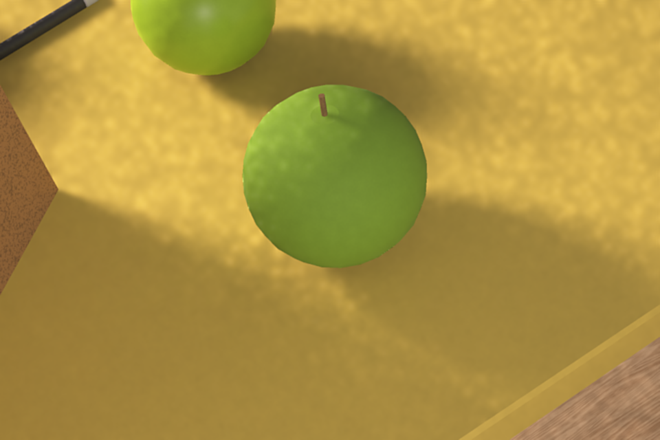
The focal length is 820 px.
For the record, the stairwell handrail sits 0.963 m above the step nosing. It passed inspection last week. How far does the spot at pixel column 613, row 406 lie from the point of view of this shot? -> Roughly 1.216 m from the viewpoint.
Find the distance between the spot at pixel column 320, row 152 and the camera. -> 0.321 m or so.
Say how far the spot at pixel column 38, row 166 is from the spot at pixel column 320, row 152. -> It's about 0.163 m.
